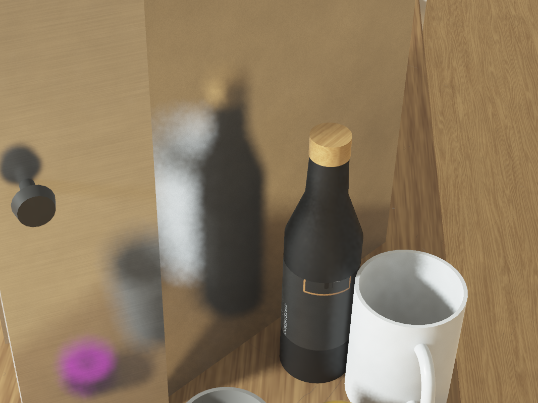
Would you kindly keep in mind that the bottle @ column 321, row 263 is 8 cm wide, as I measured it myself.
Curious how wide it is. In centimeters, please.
8 cm
